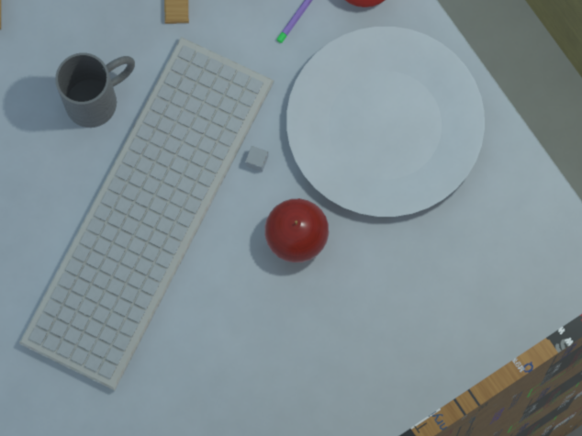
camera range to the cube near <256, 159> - 2.77 m
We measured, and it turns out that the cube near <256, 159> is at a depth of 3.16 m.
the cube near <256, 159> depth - 3.16 m
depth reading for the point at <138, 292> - 3.13 m
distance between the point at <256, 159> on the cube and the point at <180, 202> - 0.12 m
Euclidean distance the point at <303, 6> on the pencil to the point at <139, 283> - 0.47 m
